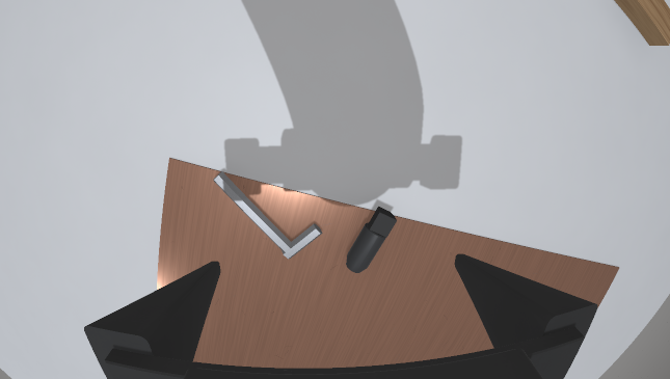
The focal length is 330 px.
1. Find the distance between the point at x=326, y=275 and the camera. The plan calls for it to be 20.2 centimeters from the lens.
23.4 centimeters
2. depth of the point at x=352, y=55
19.2 centimeters
